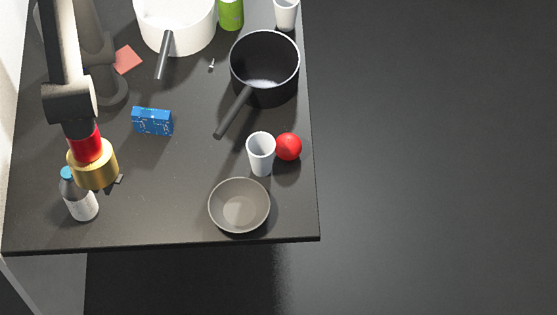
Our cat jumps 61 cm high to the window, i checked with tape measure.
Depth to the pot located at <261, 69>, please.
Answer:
The distance from the camera to the pot located at <261, 69> is 213 cm.
